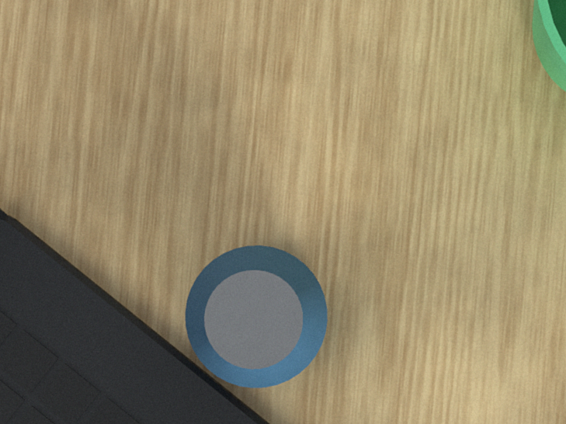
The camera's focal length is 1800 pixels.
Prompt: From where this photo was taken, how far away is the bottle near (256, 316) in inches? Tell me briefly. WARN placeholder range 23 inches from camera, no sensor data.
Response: The distance from the camera to the bottle near (256, 316) is 21.5 inches.

